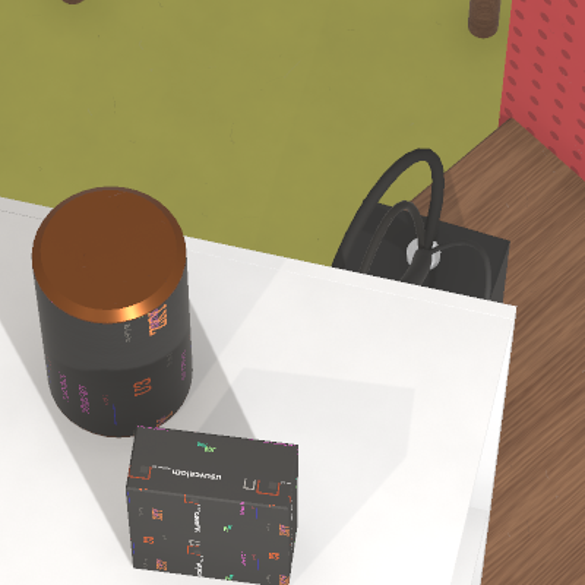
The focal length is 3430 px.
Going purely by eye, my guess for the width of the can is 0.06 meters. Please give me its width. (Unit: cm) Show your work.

Distance: about 147.8 cm
Endpoints: (39, 316), (188, 307)
Apparent span = sqrt((188 - 39)^2 + (316 - 307)^2) = 149 px
Real span = distance * apparent span / focal length = 147.8 * 149 / 3430 = 6.4 cm
